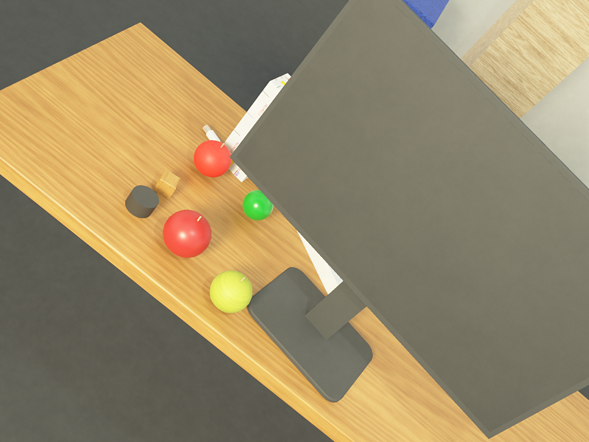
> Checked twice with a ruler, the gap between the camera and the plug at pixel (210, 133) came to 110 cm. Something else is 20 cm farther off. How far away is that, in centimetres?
130 cm.
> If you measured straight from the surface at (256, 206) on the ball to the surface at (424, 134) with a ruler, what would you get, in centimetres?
33 cm.
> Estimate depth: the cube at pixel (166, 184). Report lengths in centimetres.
94.2 cm.
